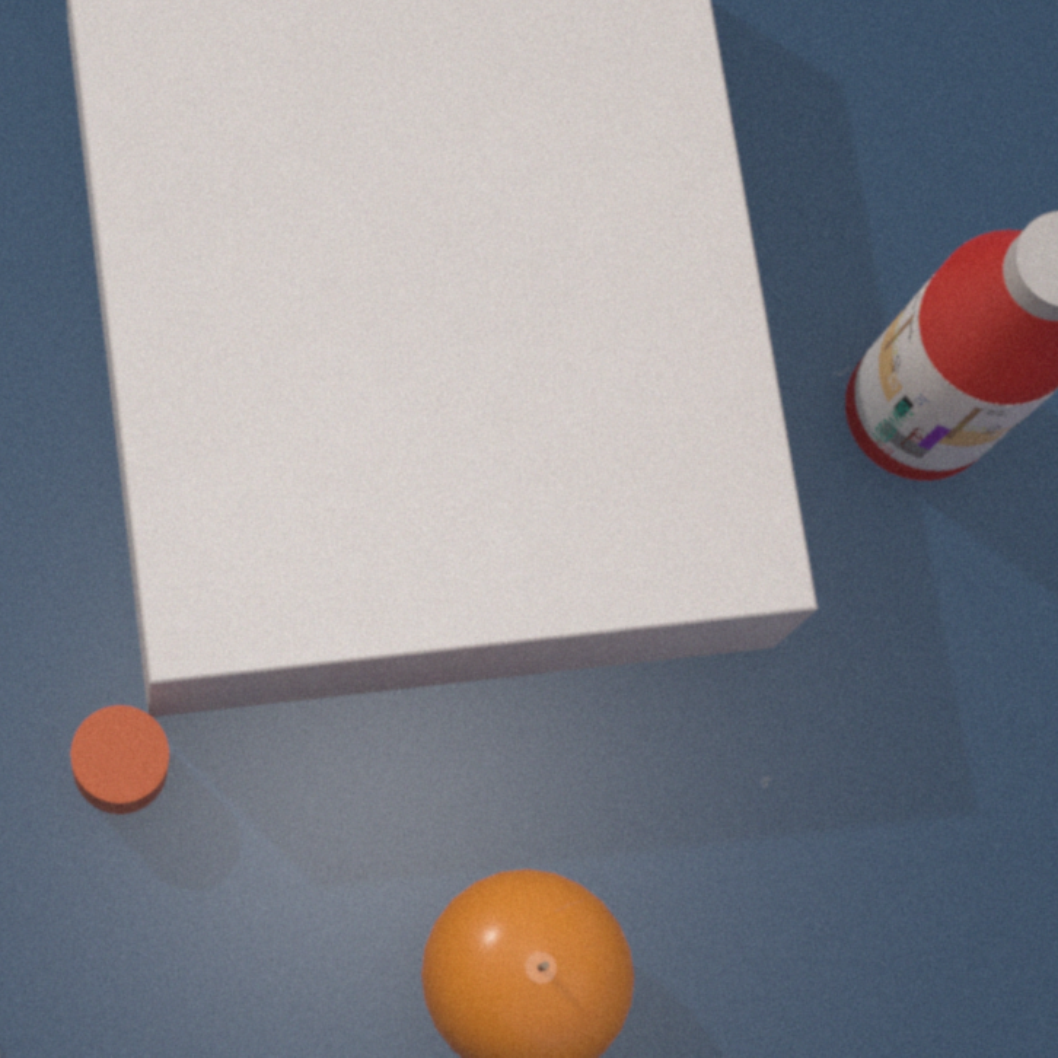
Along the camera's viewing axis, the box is 0.939 meters out.
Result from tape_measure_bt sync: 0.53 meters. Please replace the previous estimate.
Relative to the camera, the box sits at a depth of 0.53 meters.
